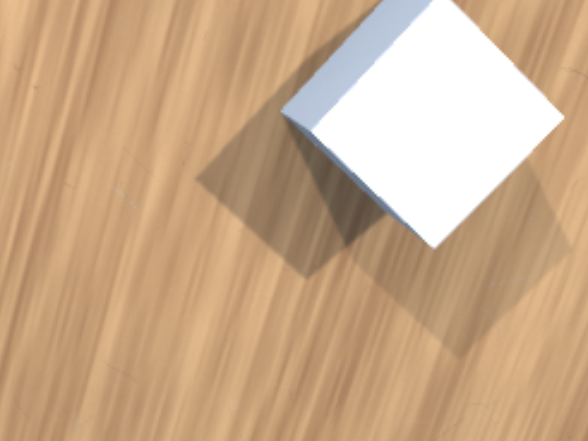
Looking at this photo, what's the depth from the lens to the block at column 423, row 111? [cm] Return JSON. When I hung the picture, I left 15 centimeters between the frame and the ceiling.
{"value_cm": 26.8}

